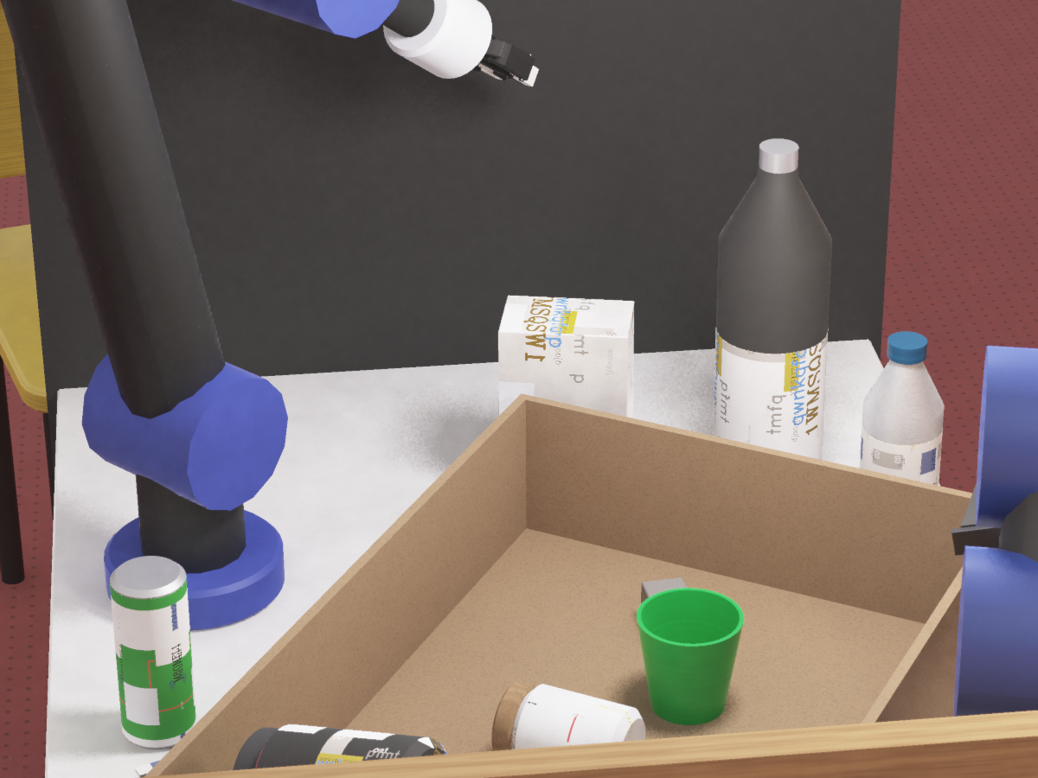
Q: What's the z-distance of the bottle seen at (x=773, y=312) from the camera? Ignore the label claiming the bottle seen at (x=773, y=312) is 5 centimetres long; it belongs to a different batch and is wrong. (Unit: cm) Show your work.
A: True span ~ 24.8 cm
Edge pixels: (765, 447), (780, 139)
Apparent span = sqrt((780 - 765)**2 + (447 - 139)**2) = 308 px
Focal length ~ 2990 px
Depth = focal length * true span / apparent span = 2990 * 24.8 / 308 = 240.8 cm
